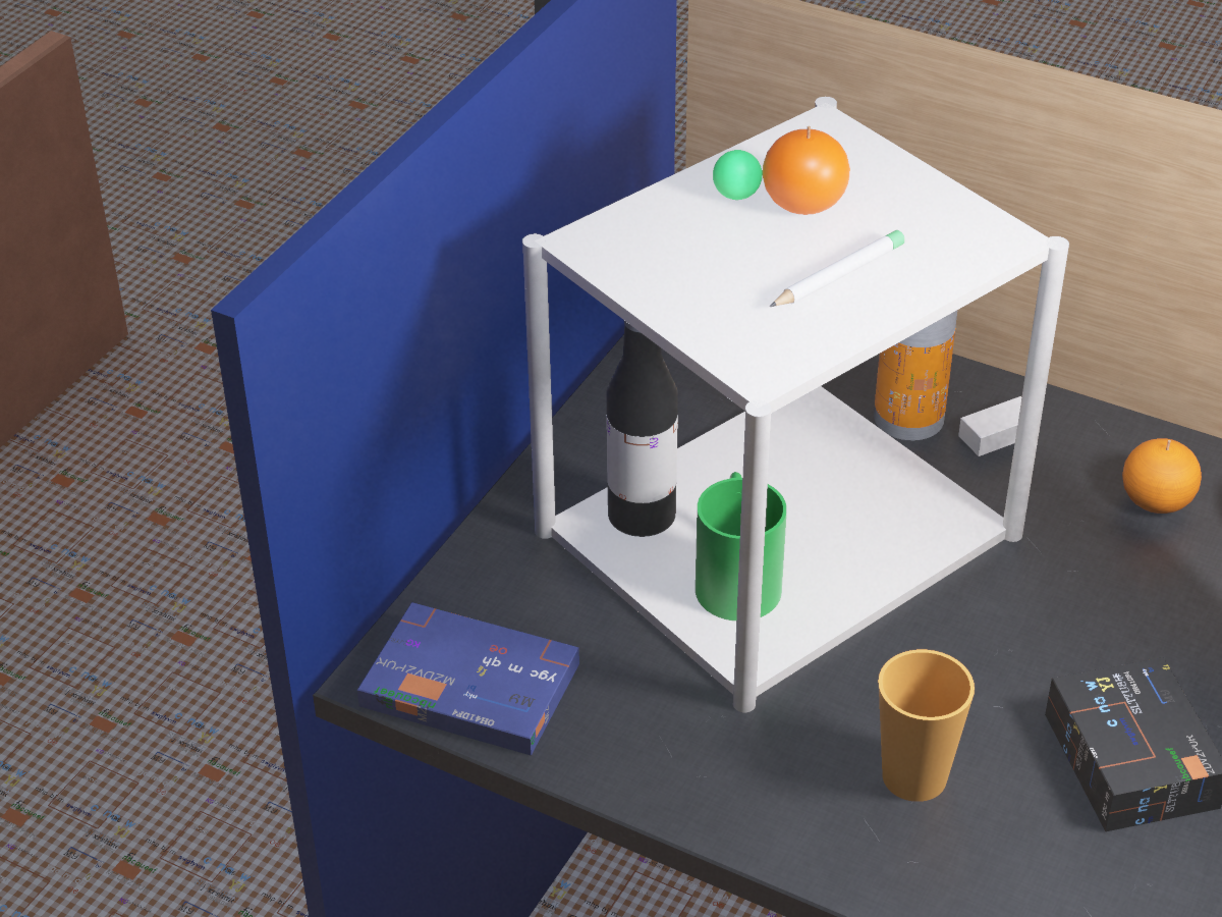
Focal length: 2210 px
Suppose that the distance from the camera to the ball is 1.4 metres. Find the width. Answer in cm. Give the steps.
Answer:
Distance = 140.0 cm, as given
Edge pixels: (713, 174), (762, 174)
Span in the image = 762 - 713 = 49 px
Actual span = distance * span in the image / focal length = 140.0 * 49 / 2210 = 3.1 cm
